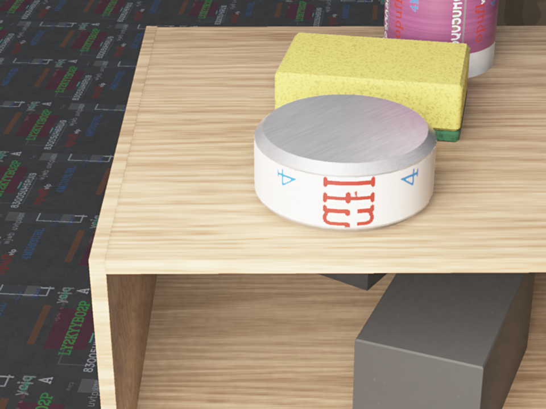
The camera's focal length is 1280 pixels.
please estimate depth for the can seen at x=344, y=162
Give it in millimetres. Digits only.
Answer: 563
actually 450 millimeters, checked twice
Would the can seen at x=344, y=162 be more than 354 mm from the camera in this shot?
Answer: Yes
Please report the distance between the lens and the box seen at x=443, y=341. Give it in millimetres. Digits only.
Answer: 496
